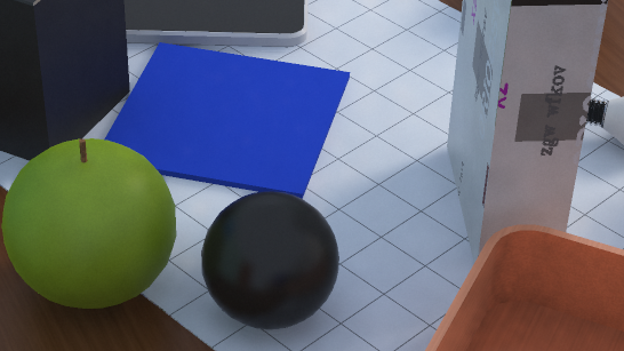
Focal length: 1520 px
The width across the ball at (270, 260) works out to 0.055 metres.
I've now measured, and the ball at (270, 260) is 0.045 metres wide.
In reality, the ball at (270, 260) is 0.045 metres wide.
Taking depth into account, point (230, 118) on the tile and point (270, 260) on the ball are 0.131 metres apart.
